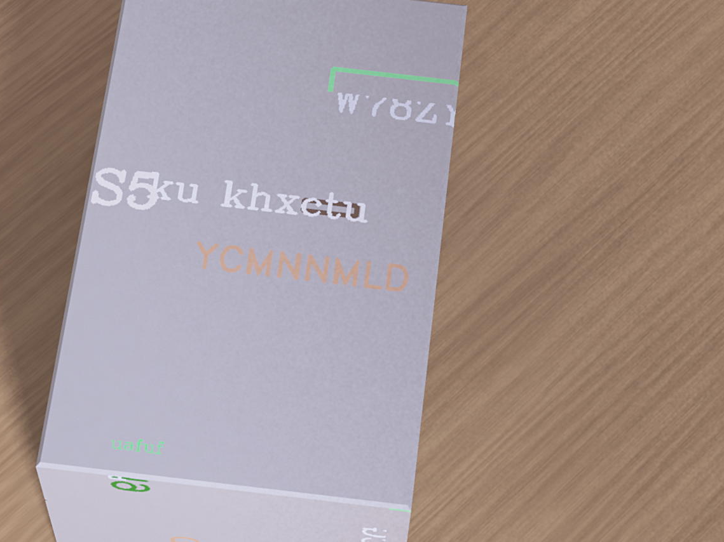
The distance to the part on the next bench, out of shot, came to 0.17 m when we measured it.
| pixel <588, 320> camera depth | 0.551 m |
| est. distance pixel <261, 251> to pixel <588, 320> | 0.1 m |
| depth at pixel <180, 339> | 0.475 m |
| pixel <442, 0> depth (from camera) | 0.587 m |
